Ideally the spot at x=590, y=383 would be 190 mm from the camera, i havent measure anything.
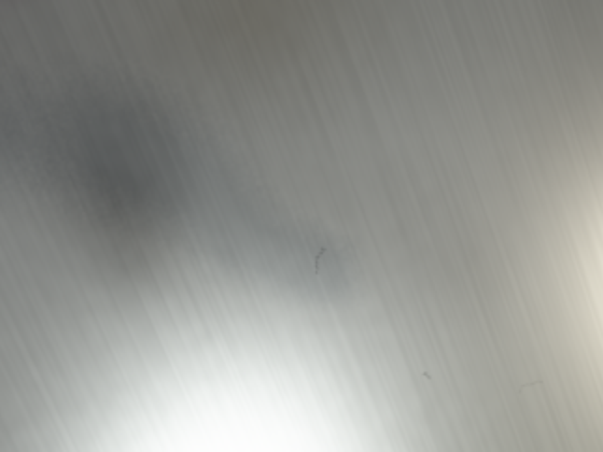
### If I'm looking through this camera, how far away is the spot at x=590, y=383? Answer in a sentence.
Relative to the camera, the spot at x=590, y=383 sits at a depth of 160 mm.

